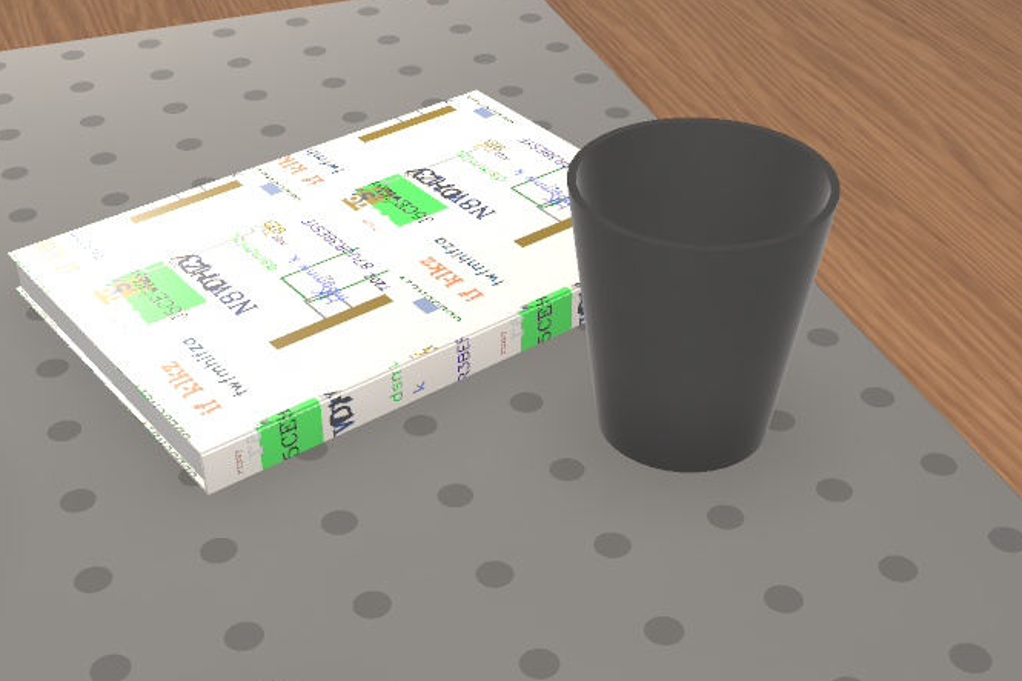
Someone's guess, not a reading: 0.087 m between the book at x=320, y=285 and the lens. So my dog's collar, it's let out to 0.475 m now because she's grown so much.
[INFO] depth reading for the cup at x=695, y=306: 0.467 m.
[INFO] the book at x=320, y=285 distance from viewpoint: 0.585 m.
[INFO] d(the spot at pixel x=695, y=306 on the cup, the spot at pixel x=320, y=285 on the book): 0.175 m.
